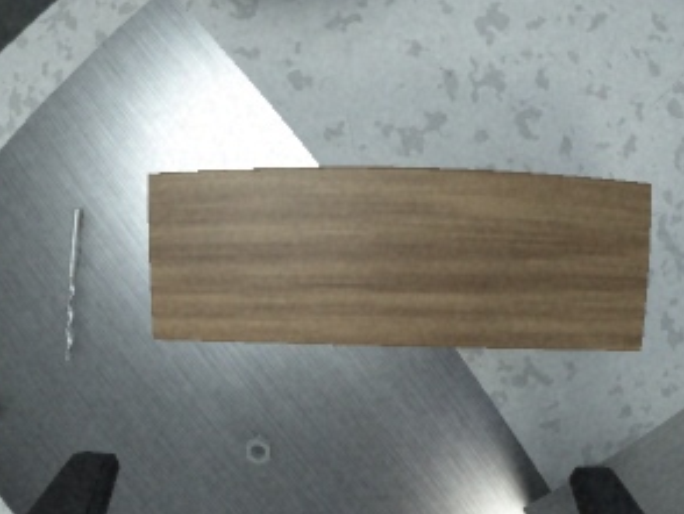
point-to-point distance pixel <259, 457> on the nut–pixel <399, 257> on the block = 10.3 centimetres
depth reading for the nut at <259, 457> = 20.9 centimetres
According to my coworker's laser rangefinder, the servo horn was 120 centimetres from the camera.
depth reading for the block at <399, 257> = 16.7 centimetres
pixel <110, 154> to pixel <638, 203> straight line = 19.3 centimetres
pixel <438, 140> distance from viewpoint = 20.1 centimetres
